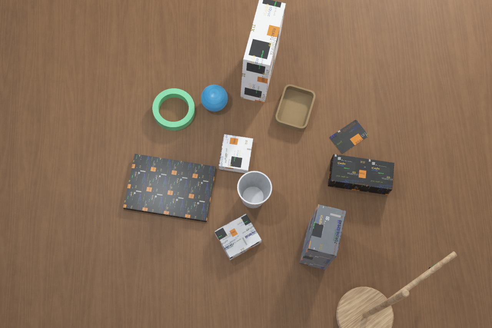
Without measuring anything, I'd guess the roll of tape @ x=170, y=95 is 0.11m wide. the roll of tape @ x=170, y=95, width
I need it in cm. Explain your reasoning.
Depth ≈ 175.3 cm
Edges: (152, 109), (194, 109)
Apparent size = 194 - 152 = 42 px
Focal length ≈ 710 px
Actual size = depth * apparent size / focal length = 175.3 * 42 / 710 = 10.4 cm
